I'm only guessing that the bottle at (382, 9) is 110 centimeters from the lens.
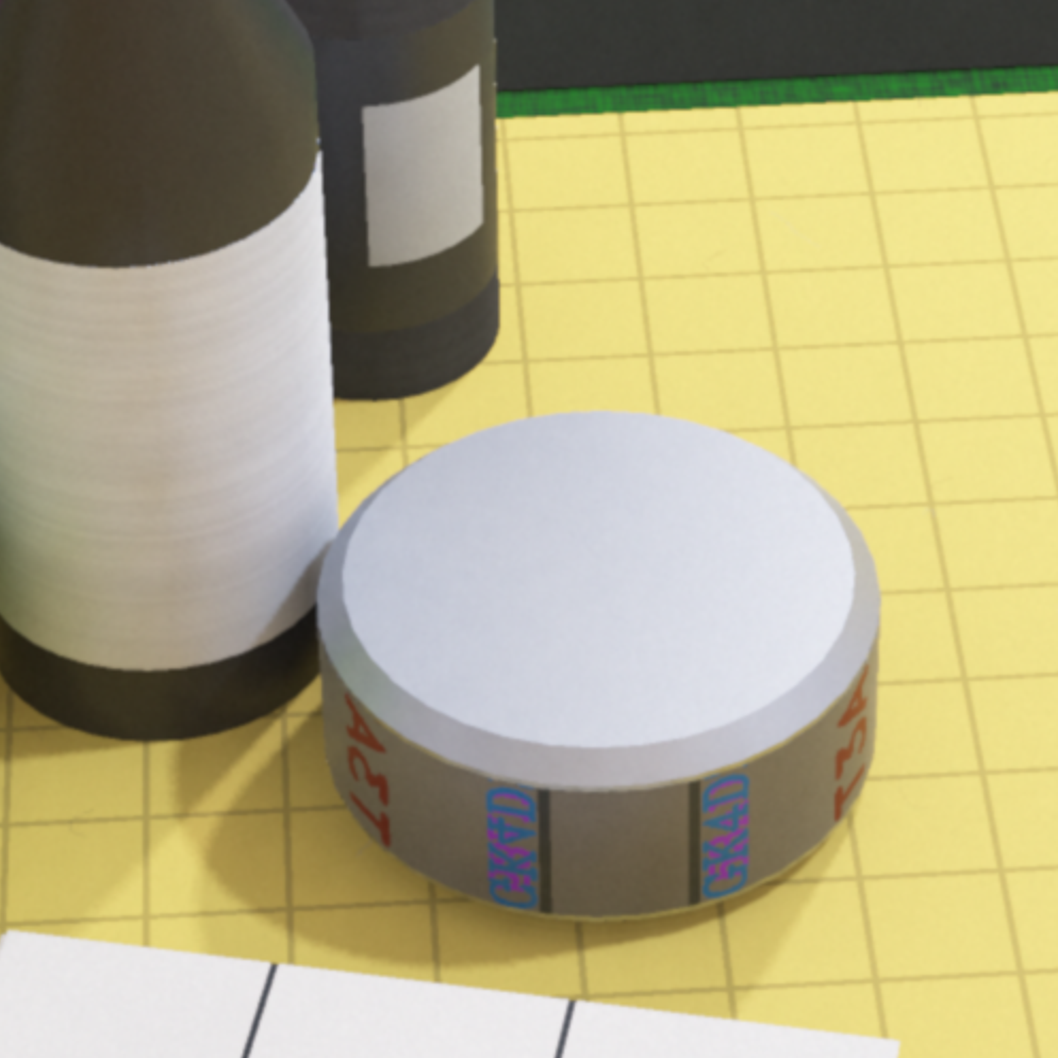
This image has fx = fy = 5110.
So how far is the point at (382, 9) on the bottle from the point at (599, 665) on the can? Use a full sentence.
As the crow flies, the point at (382, 9) on the bottle to the point at (599, 665) on the can is 12 centimeters.

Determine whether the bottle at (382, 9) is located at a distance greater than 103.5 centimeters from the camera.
Nope.

